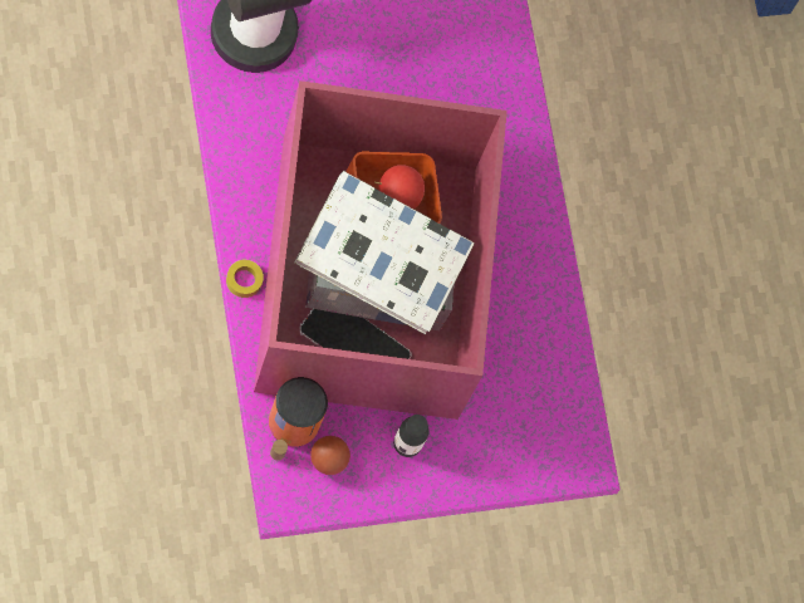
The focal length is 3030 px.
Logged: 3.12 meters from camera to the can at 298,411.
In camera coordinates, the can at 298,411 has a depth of 3.12 meters.
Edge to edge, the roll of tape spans 0.04 meters.
